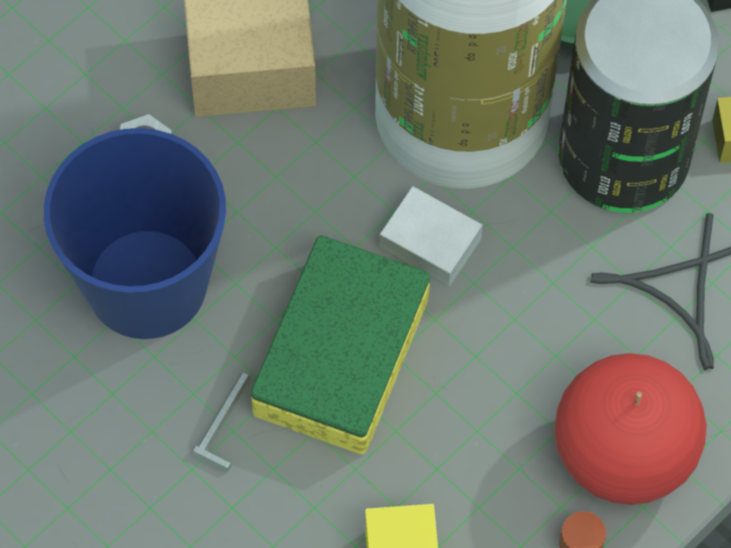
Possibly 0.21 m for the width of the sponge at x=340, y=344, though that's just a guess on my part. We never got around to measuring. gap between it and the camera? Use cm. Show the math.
Physical size ~ 6.1 cm
Edges: (281, 319), (400, 368)
Size in pixels = sqrt((400 - 281)**2 + (368 - 319)**2) = 129 px
Focal length ~ 2780 px
Depth = focal length * physical size / size in pixels = 2780 * 6.1 / 129 = 131.5 cm
